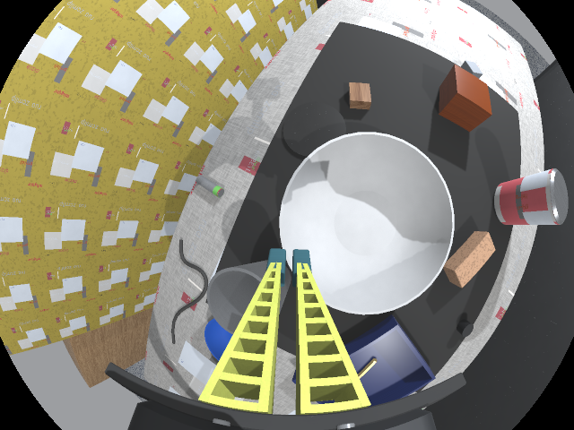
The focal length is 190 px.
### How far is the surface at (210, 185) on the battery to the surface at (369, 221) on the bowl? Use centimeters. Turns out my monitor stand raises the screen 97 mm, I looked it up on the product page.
~22.1 cm.

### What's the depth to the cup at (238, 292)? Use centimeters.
~20.8 cm.

